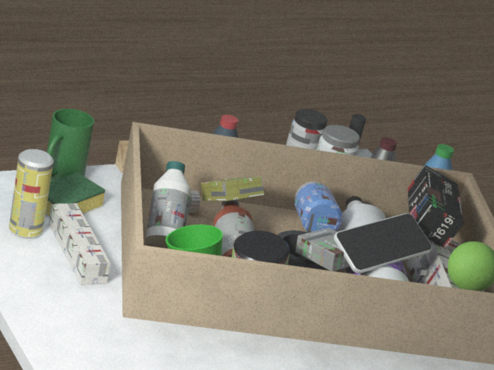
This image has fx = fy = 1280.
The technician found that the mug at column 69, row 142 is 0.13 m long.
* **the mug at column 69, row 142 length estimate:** 0.13 m.
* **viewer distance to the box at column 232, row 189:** 2.27 m.
